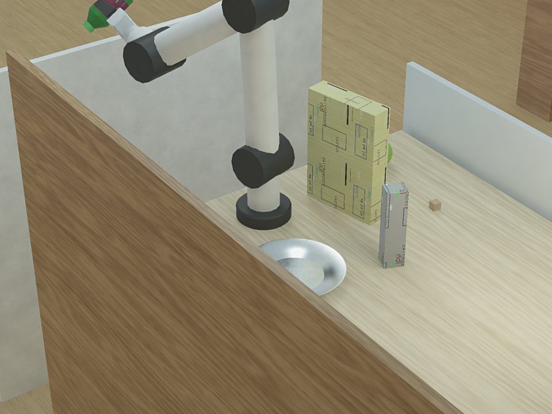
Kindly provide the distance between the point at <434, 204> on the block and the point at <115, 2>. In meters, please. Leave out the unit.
0.89

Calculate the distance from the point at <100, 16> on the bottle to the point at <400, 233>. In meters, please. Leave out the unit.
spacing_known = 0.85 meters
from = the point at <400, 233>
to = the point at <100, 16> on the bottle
0.85

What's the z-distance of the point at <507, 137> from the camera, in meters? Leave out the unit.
2.83

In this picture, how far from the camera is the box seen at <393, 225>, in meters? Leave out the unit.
2.57

